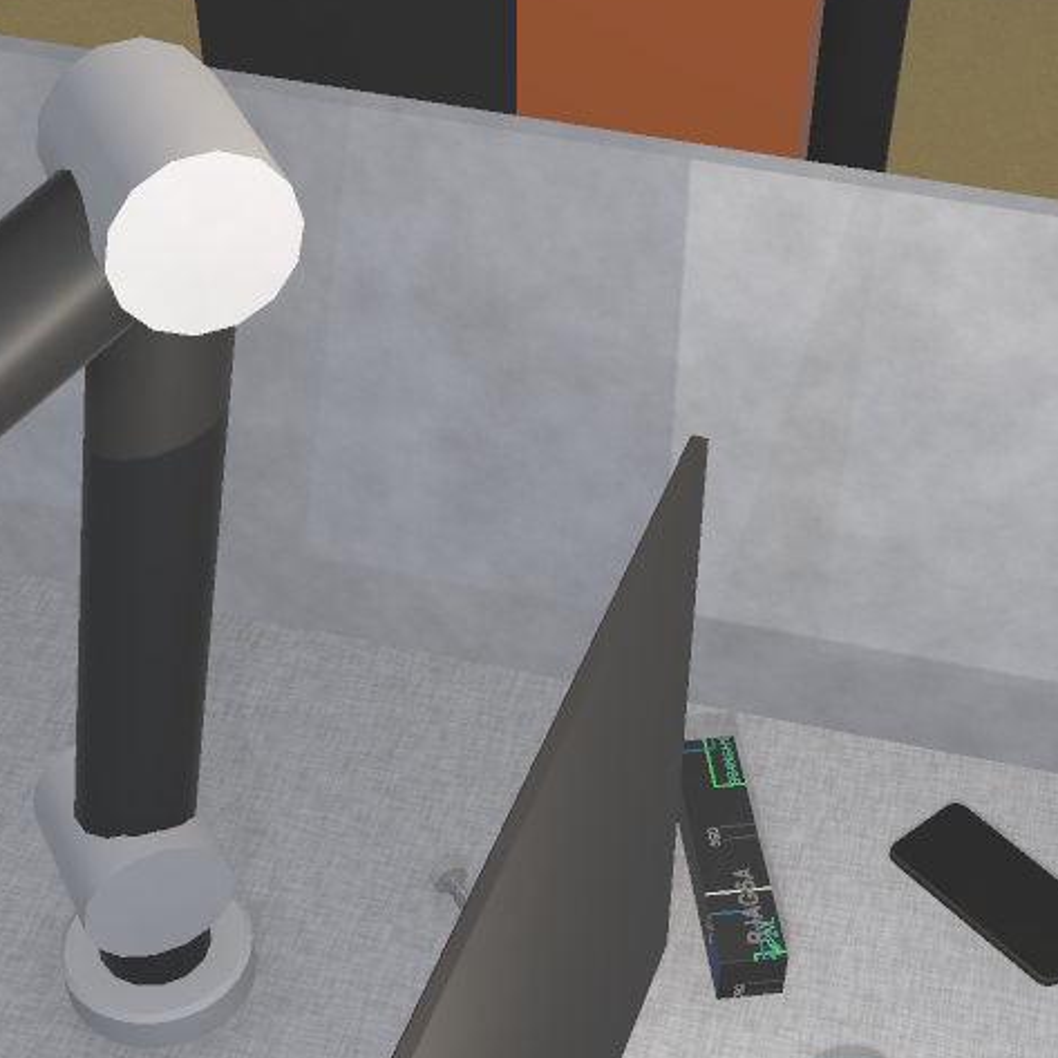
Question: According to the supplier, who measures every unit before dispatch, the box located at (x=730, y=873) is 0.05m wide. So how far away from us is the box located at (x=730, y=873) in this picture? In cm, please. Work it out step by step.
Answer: Actual span = 5.0 cm, as given
Endpoints: (689, 876), (764, 860)
Span in pixels = √((764 − 689)² + (876 − 860)²) = 77 px
Focal length ≈ 2140 px
Depth = focal length × actual span / span in pixels = 2140 × 5.0 / 77 = 139.0 cm
